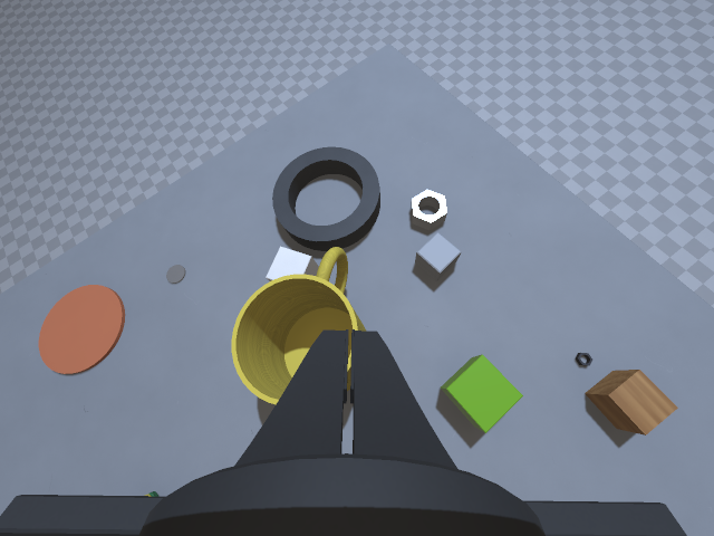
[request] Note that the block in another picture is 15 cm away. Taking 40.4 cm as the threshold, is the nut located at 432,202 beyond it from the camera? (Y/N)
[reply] N
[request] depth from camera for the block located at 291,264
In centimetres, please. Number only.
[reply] 28.5
